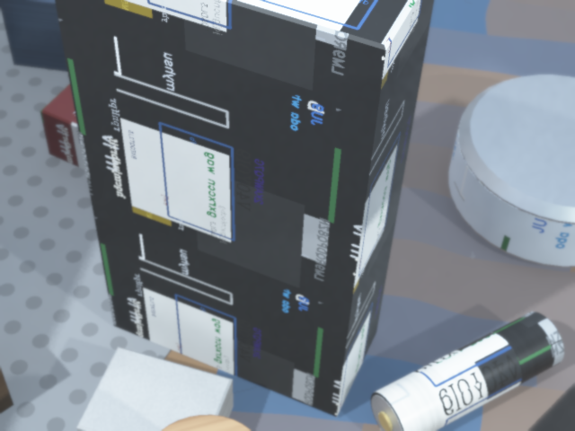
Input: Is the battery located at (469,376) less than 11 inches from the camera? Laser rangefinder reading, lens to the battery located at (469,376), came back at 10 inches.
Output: yep
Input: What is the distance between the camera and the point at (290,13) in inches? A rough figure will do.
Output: 7 inches
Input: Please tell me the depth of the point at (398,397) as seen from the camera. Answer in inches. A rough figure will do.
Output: 10 inches
